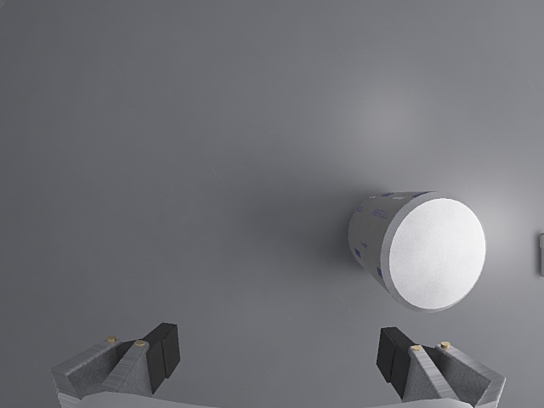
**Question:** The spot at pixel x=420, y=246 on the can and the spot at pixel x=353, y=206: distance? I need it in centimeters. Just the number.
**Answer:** 11.3

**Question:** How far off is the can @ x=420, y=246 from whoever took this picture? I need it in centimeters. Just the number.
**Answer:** 15.7

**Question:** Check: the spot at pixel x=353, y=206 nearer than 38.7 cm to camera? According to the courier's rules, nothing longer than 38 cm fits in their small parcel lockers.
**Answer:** Yes.

